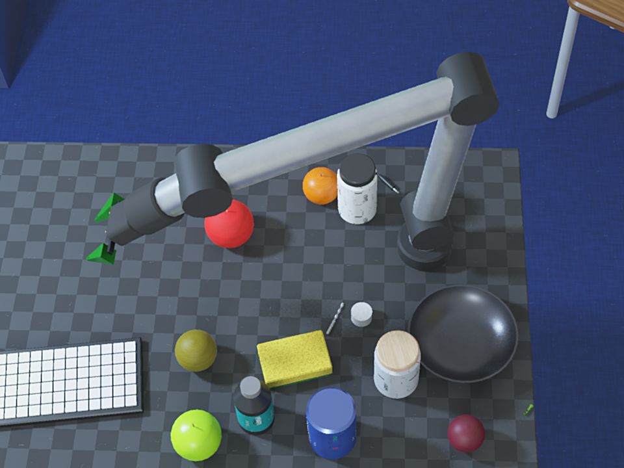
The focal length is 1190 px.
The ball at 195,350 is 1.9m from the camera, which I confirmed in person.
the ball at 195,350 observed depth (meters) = 1.9
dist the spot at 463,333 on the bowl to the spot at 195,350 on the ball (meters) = 0.4
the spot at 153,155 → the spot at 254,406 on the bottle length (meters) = 0.6
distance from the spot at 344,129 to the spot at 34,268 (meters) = 0.7
